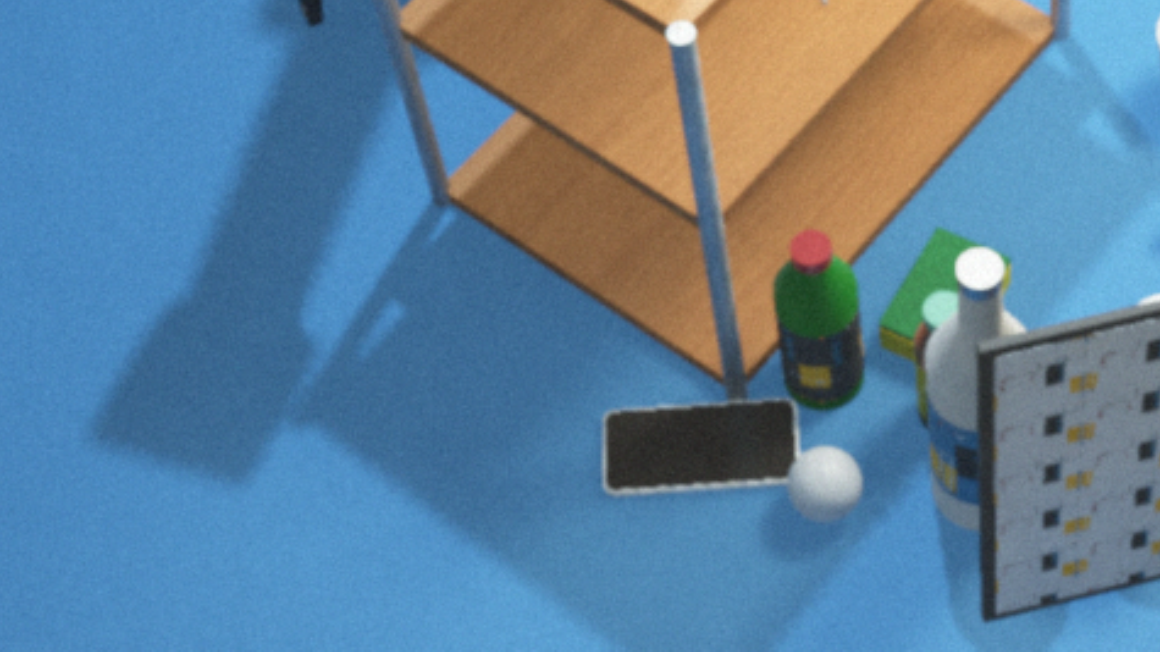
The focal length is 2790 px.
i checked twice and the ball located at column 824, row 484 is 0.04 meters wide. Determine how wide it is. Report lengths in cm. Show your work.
Actual size ≈ 4.0 cm, as given
So the width is 4.0 cm.
